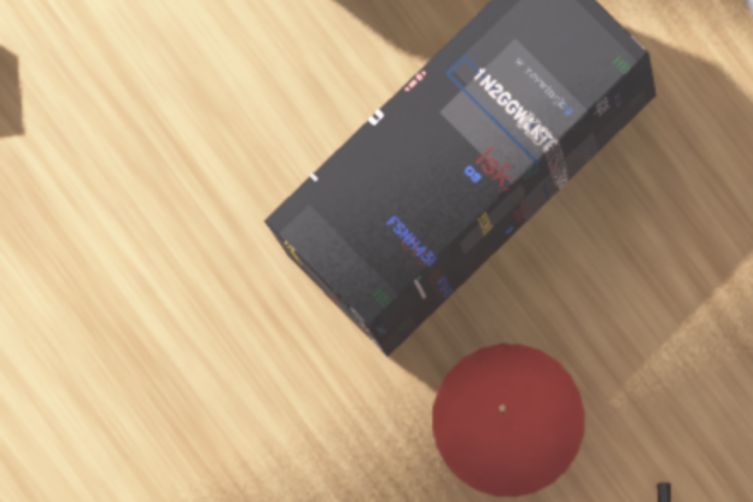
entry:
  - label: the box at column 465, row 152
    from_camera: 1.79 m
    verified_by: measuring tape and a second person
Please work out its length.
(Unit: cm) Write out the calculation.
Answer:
Depth = 179.0 cm (from the question)
Endpoints: (323, 290), (609, 13)
Size in pixels = √((609 - 323)² + (290 - 13)²) = 398 px
Focal length ≈ 4570 px
True size = depth × size in pixels / focal length = 179.0 × 398 / 4570 = 15.6 cm
